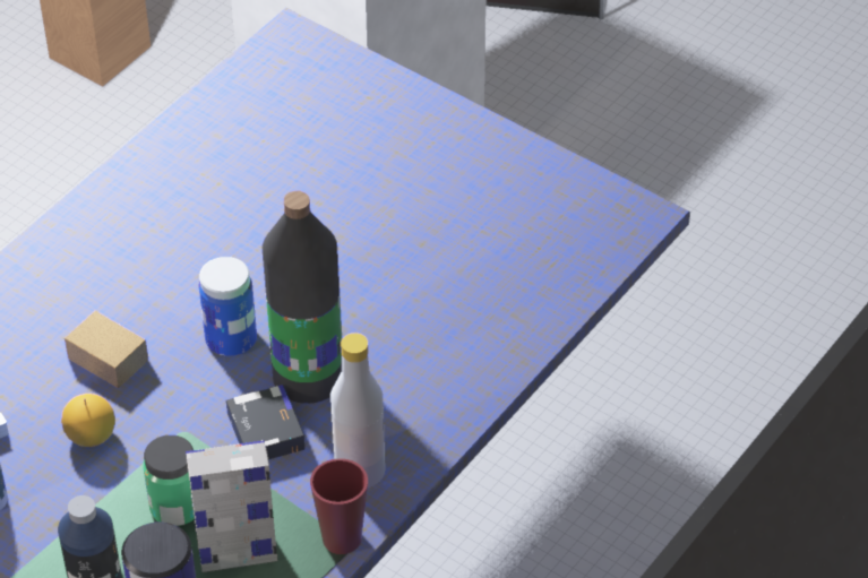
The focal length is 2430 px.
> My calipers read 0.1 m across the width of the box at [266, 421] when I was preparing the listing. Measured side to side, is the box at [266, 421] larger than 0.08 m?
Yes.
